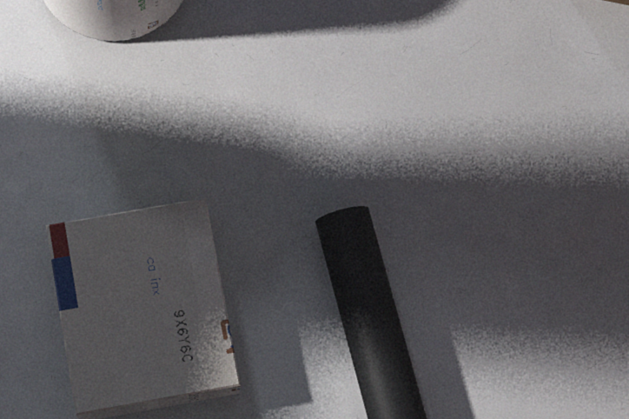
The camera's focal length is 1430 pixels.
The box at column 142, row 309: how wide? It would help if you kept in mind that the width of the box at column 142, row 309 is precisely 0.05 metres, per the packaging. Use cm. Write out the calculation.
True size = 5.0 cm (given)
So the width is 5.0 cm.
